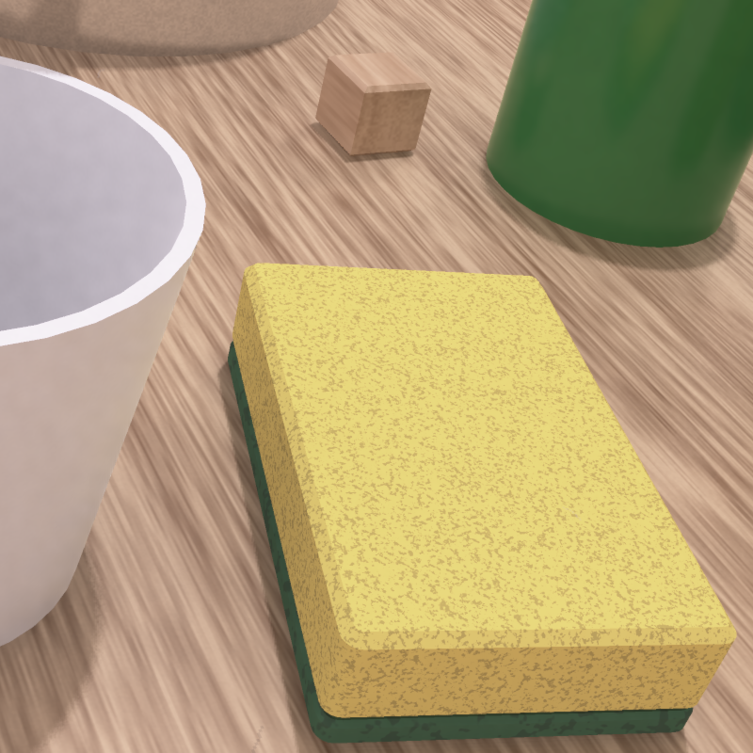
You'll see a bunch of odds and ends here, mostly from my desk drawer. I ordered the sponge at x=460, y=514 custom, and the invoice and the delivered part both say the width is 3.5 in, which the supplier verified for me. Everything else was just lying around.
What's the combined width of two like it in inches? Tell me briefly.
That comes to 7 in.
